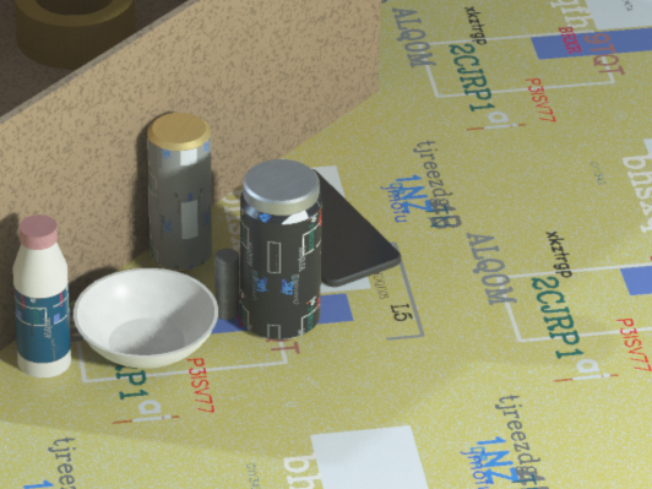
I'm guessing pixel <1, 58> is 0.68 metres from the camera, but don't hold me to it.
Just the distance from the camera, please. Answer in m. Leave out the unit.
3.09

